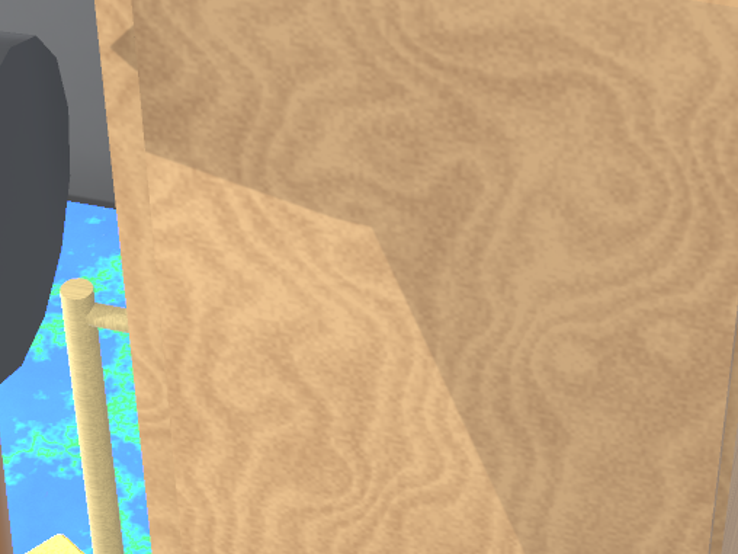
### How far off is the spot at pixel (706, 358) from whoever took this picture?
70.2 cm.

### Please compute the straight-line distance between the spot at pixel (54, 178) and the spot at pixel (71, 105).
64.9 cm.

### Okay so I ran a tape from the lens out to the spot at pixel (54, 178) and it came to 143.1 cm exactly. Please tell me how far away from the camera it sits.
143.1 cm.

